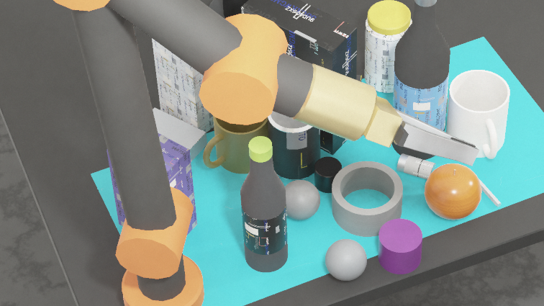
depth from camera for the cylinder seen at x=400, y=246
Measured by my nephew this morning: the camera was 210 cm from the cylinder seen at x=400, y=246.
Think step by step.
Depth = 210.0 cm (as stated)
No estimate is needed, so the answer is 210.0 cm.
